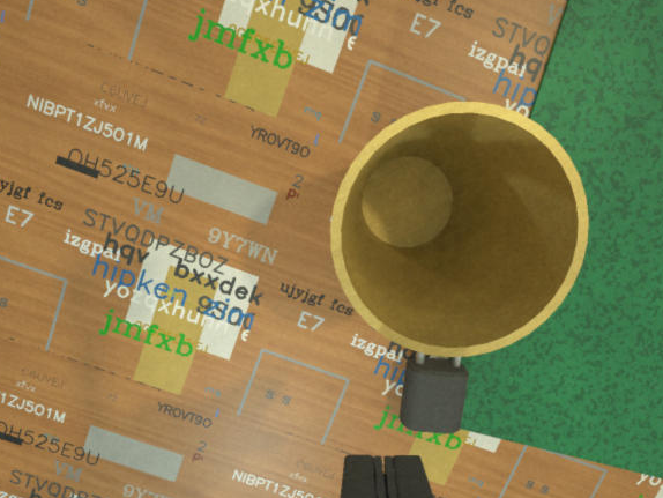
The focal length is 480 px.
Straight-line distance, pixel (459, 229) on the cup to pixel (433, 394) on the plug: 8.5 centimetres.
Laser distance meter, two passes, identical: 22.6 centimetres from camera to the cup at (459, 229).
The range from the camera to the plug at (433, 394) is 24.2 centimetres.
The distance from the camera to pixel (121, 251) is 25.3 centimetres.
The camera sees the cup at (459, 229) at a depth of 22.6 centimetres.
